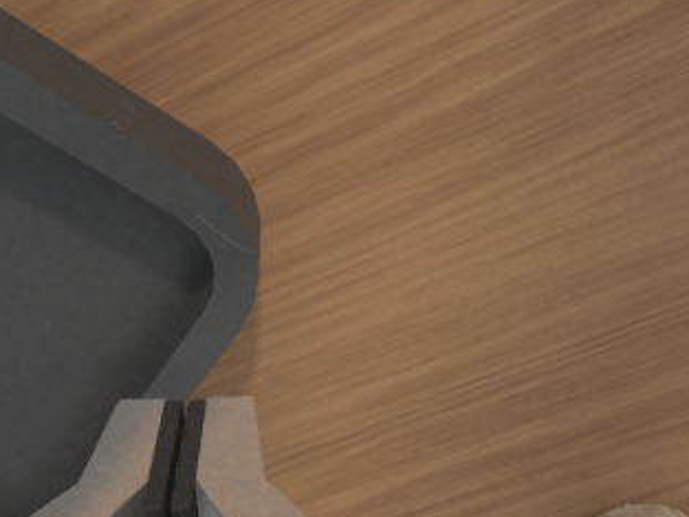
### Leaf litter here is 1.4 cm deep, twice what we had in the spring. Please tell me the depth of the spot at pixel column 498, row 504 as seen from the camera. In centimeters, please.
18.3cm.

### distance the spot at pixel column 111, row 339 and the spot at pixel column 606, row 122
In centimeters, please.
Just about 9.8cm.

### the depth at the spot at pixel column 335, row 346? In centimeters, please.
Somewhere near 16.1cm.

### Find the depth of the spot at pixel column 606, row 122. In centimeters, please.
Roughly 14.4cm from the viewpoint.

